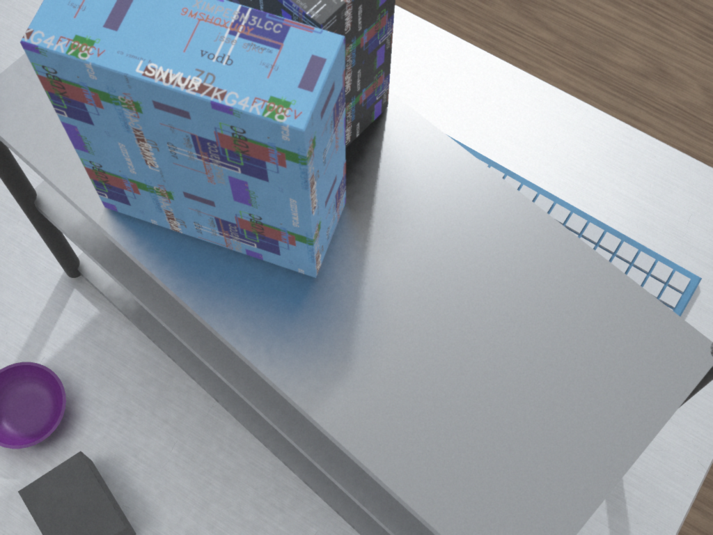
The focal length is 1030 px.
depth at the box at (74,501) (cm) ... 89.2
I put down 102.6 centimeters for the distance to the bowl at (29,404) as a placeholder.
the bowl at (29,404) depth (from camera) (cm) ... 96.6
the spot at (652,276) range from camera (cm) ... 100.8
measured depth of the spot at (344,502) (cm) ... 92.2
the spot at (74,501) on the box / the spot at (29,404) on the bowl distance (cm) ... 12.2
